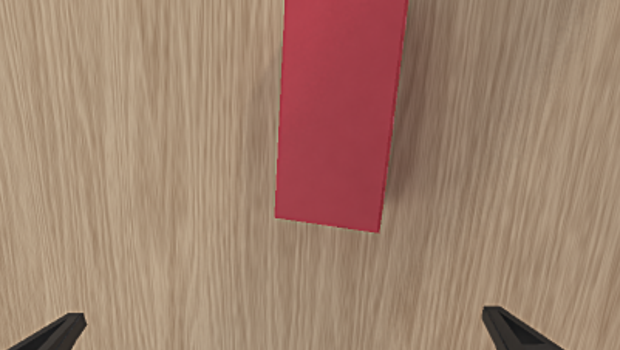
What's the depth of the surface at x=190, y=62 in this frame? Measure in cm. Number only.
21.7

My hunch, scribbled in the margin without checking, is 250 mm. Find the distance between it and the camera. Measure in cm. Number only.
21.7

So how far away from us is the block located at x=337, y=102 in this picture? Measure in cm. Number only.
16.7

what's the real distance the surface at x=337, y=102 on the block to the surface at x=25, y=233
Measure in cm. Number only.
23

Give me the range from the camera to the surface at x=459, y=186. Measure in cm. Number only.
20.2

